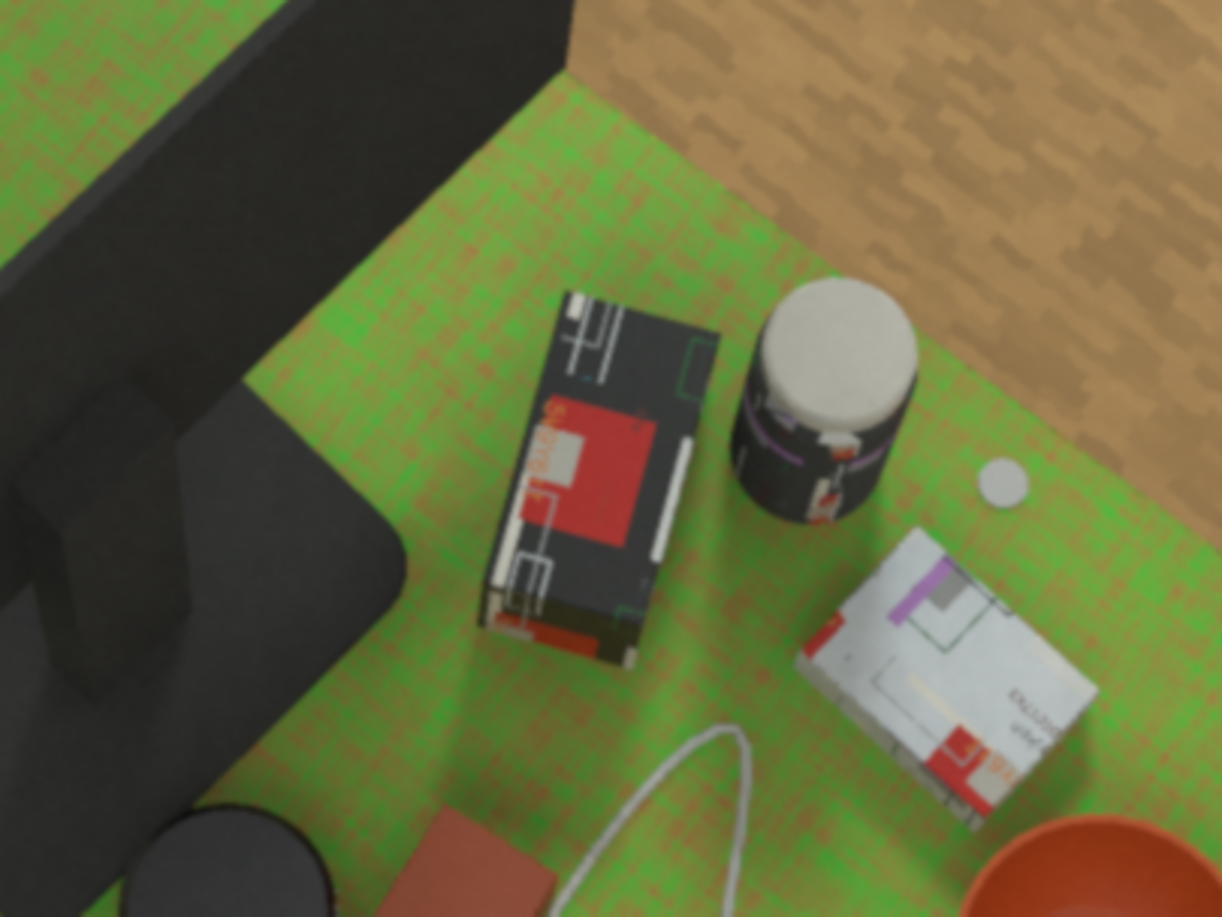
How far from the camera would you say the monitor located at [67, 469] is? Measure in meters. 1.71 m
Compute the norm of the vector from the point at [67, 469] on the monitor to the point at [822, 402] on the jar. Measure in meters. 0.32 m
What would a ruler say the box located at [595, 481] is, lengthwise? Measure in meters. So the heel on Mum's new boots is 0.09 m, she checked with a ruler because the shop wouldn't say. 0.14 m
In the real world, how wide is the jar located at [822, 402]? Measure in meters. 0.06 m
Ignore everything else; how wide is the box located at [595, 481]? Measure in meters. 0.06 m
